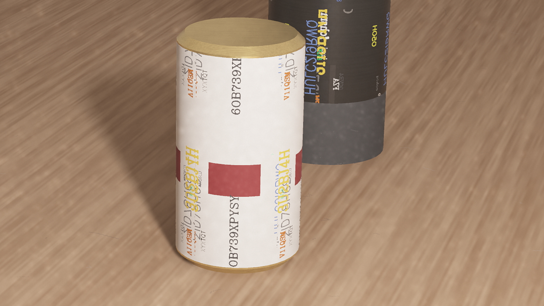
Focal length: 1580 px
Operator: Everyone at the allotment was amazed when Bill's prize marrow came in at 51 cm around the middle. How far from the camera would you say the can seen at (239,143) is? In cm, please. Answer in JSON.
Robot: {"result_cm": 79}
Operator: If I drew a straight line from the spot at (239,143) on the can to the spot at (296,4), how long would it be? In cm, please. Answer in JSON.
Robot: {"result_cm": 19}
